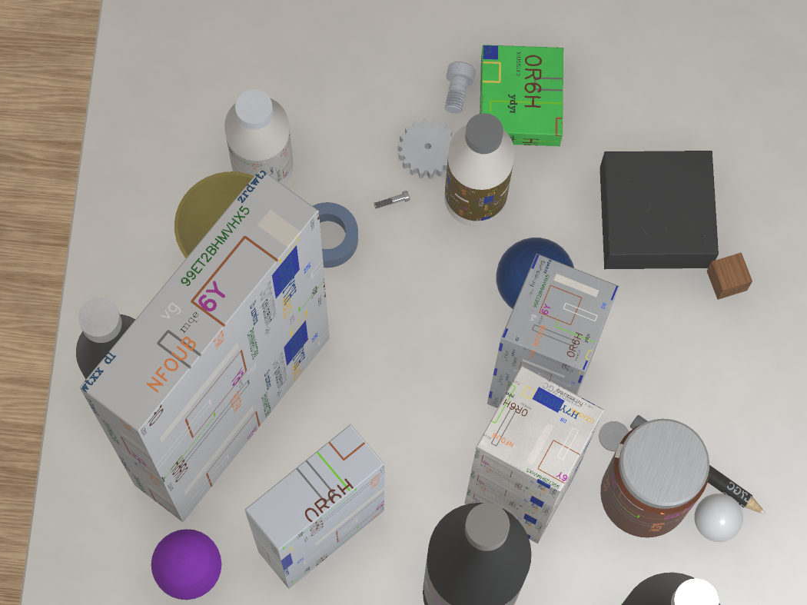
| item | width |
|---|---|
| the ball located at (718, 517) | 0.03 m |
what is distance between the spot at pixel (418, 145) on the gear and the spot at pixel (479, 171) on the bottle approx. 0.1 m
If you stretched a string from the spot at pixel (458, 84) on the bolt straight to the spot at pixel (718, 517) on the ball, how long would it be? approx. 0.34 m
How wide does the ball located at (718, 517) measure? 0.03 m
